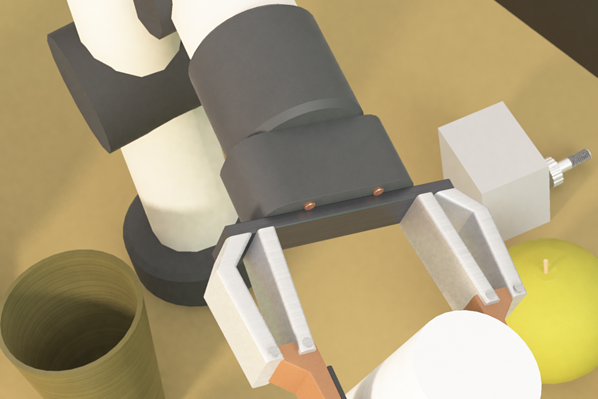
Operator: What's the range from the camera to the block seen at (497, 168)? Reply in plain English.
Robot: Roughly 83.7 centimetres from the viewpoint.
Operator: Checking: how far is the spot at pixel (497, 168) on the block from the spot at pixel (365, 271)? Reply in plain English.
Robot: Around 10.7 centimetres, point to point.
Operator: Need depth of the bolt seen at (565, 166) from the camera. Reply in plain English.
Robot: 88.4 centimetres or so.
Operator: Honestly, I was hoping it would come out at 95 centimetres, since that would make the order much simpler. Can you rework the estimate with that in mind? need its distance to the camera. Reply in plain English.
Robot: 88.4 centimetres or so.
